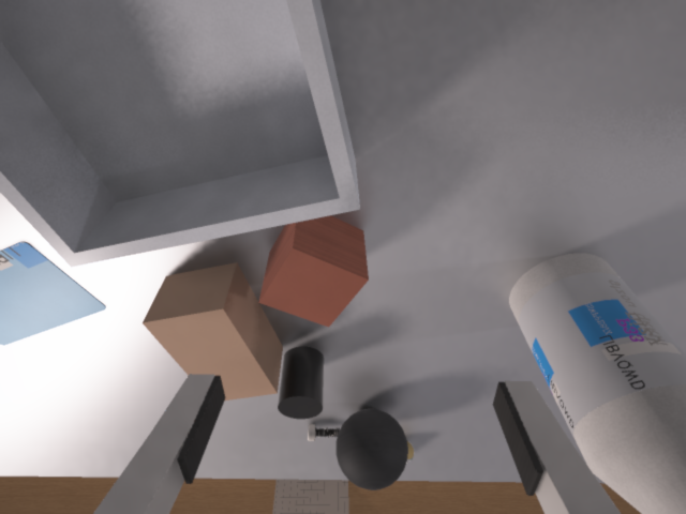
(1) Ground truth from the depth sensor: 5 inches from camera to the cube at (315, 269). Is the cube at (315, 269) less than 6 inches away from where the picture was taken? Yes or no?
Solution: yes
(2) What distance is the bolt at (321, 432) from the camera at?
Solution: 10 inches
